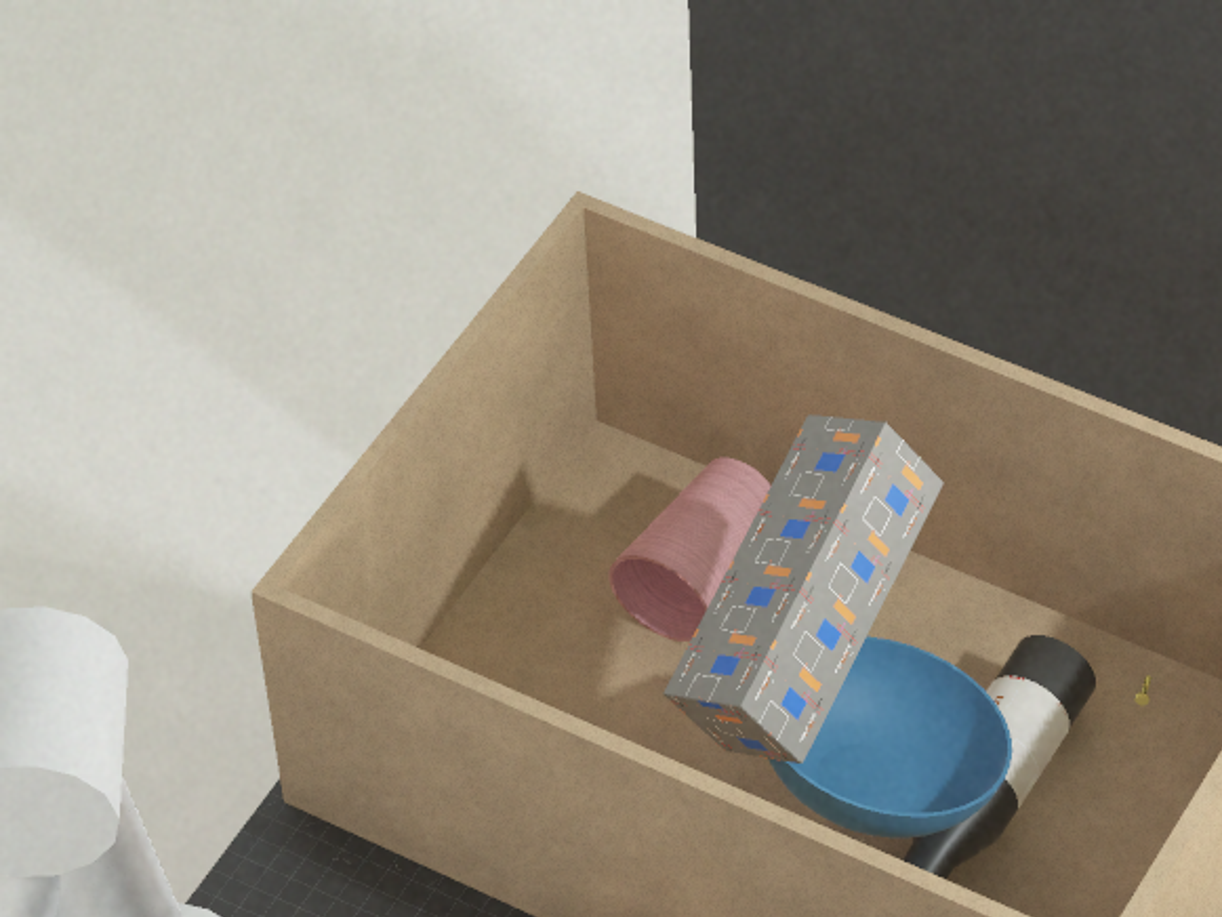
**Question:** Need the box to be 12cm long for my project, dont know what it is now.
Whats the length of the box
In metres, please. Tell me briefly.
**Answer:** Somewhere around 0.23 meters.

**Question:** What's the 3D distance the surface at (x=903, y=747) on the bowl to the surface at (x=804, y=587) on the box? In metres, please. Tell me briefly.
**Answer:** Close to 0.19 meters.

